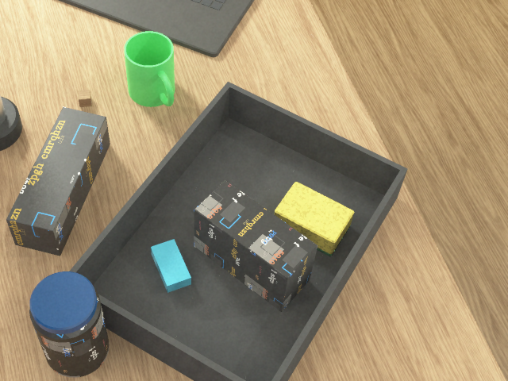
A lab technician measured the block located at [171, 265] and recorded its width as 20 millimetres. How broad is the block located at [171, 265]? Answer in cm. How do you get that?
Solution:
Real size ≈ 2.0 cm (from the question)
So the width is 2.0 cm.
